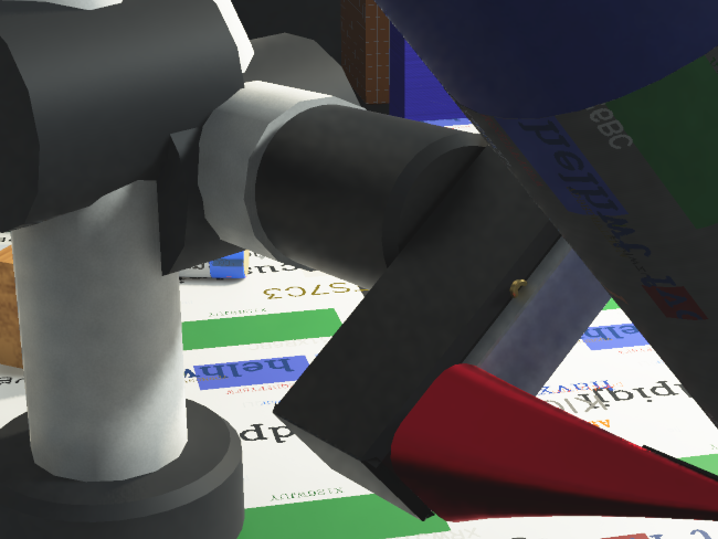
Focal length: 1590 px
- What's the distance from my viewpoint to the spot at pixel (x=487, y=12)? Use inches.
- around 8.4 inches
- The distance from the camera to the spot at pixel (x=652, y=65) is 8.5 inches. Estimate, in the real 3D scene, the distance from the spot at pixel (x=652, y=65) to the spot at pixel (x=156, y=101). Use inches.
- around 11.4 inches
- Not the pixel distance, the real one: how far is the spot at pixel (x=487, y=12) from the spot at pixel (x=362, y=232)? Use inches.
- around 8.2 inches
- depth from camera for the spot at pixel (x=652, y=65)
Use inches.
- 8.5 inches
